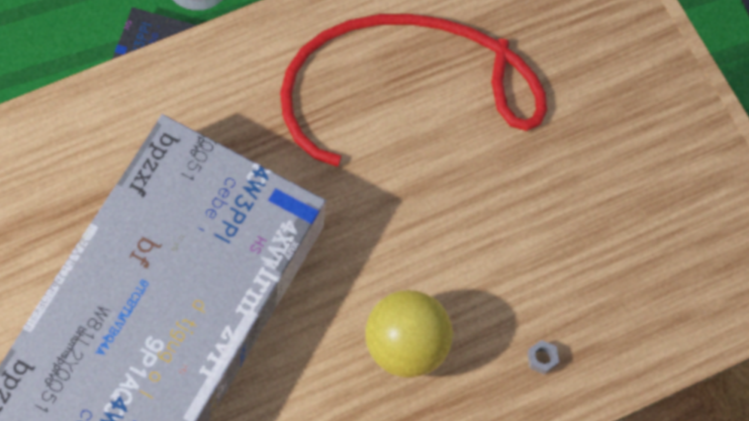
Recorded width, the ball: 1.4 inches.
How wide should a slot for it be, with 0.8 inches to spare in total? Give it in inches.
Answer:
2.2 inches
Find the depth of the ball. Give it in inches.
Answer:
31.7 inches
